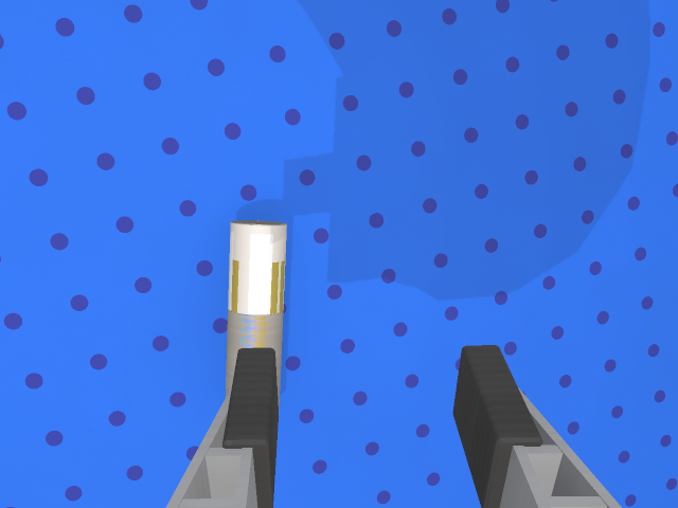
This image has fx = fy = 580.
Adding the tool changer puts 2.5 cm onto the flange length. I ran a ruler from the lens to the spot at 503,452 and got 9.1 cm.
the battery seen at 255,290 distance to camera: 18.5 cm.
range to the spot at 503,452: 9.1 cm.
